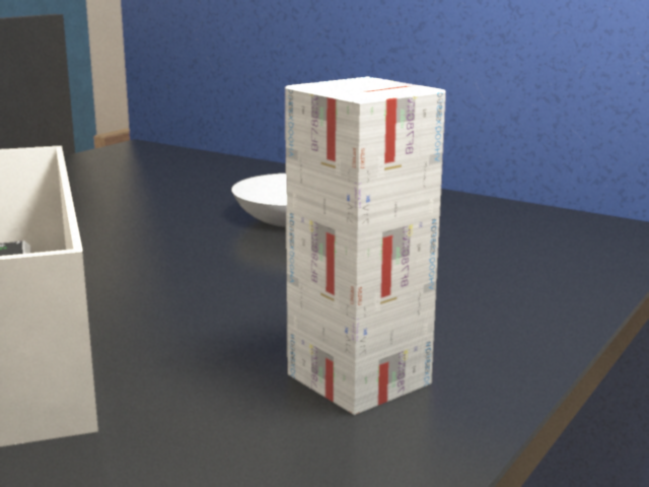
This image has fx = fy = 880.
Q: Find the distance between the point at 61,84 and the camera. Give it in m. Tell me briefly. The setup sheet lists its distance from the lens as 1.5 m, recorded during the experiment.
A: Depth: 1.5 m.
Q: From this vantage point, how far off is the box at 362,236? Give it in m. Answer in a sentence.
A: That's 0.553 m.
